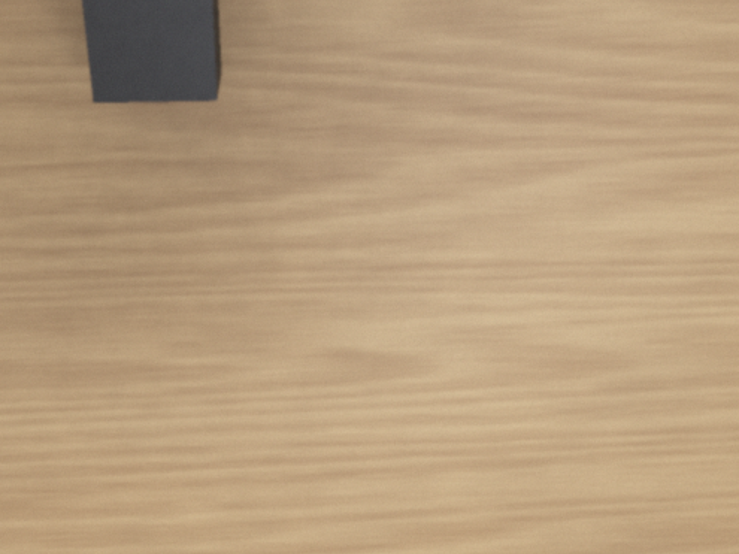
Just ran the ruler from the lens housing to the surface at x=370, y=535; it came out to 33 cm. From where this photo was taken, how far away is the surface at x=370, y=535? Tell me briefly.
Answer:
Based on your figure, 33 cm.
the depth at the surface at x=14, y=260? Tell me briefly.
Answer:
The depth is 26.6 cm.
